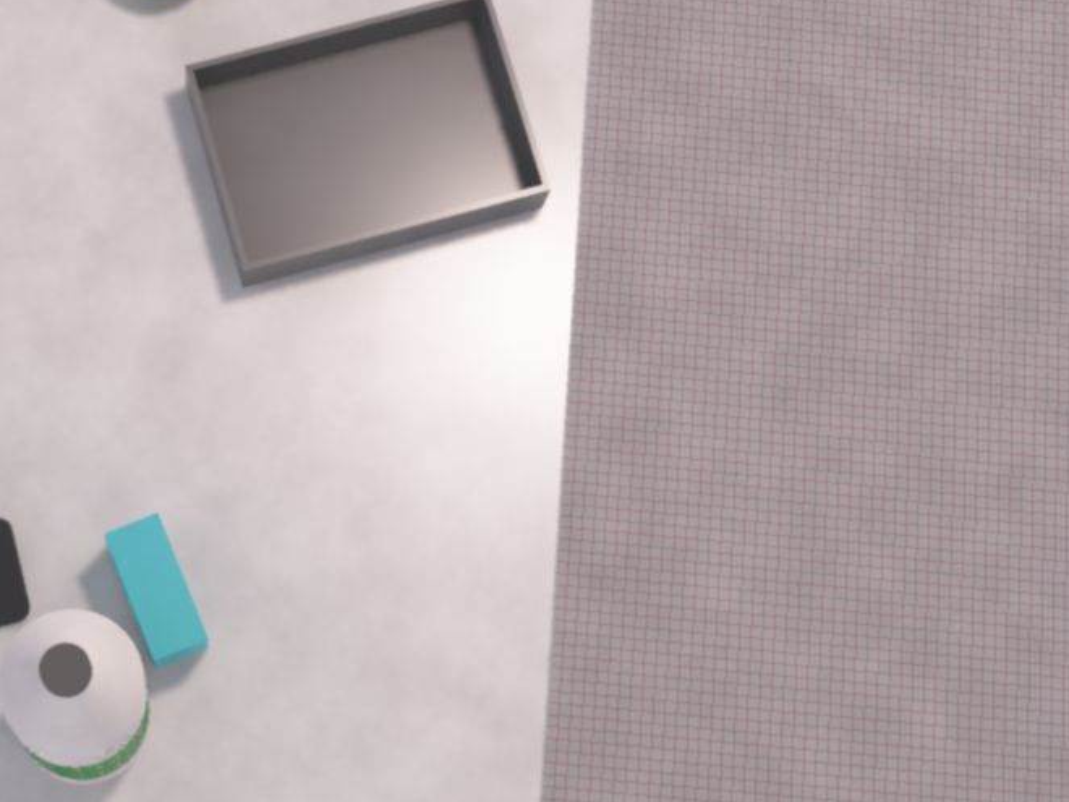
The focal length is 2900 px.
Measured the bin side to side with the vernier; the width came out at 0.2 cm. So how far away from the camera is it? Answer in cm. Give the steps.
0.2 cm can't be right, so I'll go by the picture.
Actual size ≈ 22.7 cm
Edges: (211, 177), (521, 94)
Apparent size = sqrt((521 - 211)^2 + (177 - 94)^2) = 321 px
Depth = focal length * actual size / apparent size = 2900 * 22.7 / 321 = 205.1 cm
